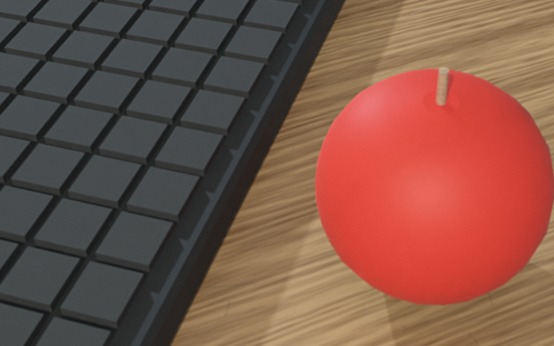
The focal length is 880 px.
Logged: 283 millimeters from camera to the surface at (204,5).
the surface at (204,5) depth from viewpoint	283 millimeters
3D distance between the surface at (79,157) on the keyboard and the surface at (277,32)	74 millimeters
